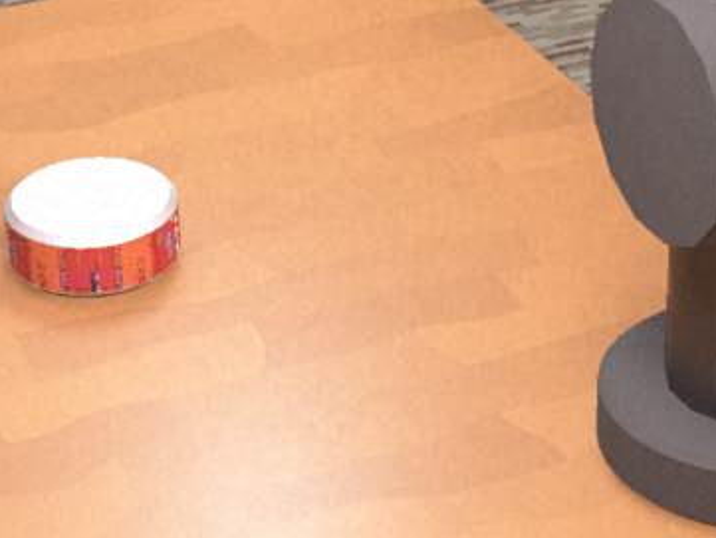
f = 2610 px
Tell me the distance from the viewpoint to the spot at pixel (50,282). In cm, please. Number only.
126.2
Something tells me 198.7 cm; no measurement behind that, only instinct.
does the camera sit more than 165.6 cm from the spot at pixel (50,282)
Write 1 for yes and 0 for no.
0
